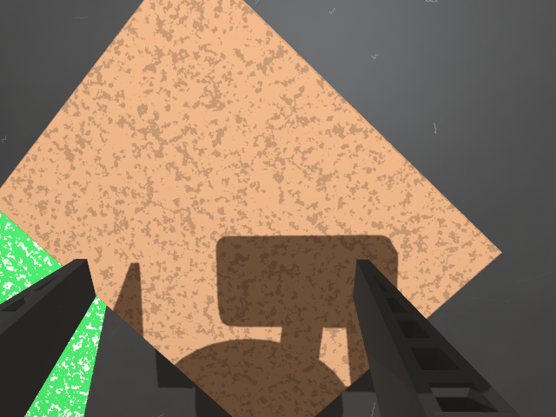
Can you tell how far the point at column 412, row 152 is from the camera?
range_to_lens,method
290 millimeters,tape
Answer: 290 millimeters.
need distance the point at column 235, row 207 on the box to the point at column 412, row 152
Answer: Around 165 millimeters.
